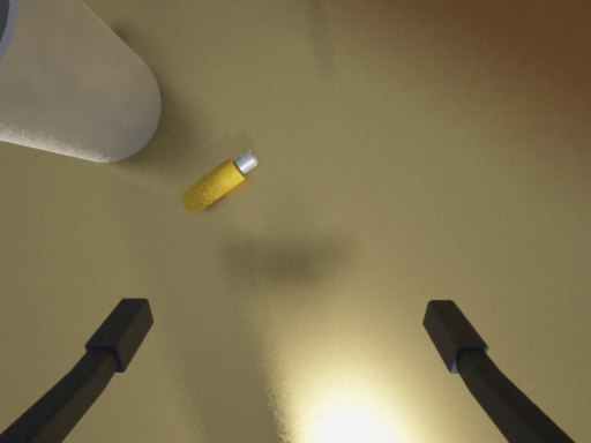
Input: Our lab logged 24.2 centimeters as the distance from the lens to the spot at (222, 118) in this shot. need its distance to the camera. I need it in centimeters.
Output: 24.2 centimeters.
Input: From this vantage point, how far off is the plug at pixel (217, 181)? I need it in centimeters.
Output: 22.4 centimeters.
